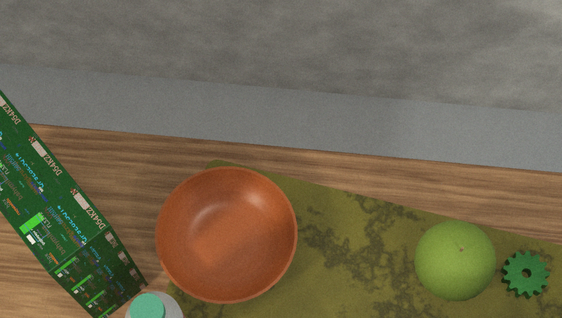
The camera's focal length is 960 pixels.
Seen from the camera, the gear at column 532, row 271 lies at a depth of 38.2 inches.
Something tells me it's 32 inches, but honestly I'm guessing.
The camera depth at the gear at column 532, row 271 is 38.2 inches.
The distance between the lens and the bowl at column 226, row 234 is 39.4 inches.
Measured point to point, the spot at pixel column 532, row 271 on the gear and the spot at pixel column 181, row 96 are 35.4 inches apart.
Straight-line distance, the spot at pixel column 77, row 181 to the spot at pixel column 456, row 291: 16.3 inches.
